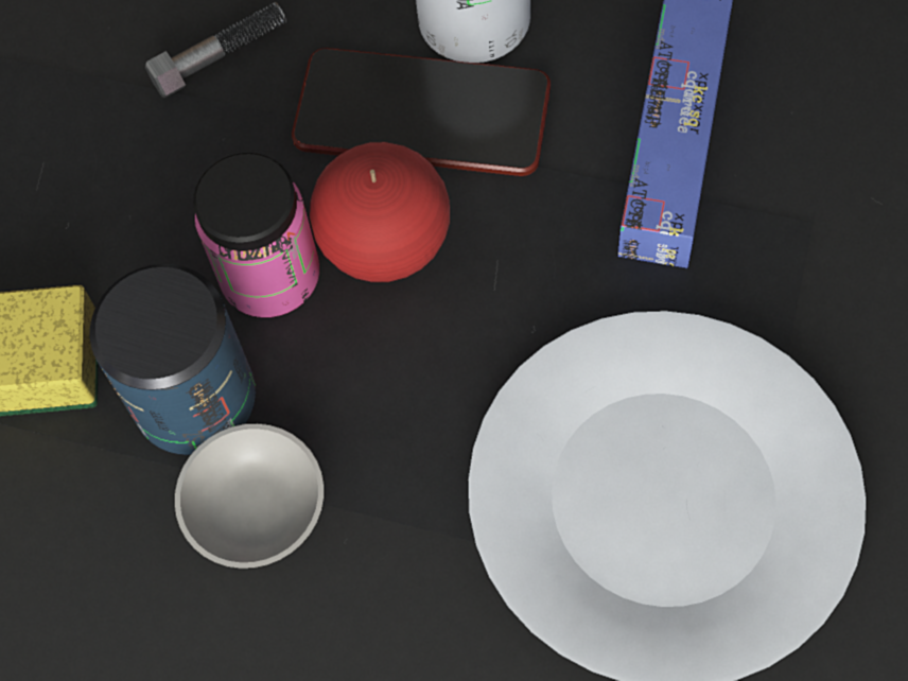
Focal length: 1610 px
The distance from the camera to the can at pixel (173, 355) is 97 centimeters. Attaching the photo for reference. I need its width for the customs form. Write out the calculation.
Distance ≈ 97.0 cm (as stated)
Endpoints: (114, 389), (230, 323)
Apparent size = √((230 − 114)² + (389 − 323)²) = 133 px
Actual size = distance × apparent size ÷ focal length = 97.0 × 133 ÷ 1610 = 8.0 cm
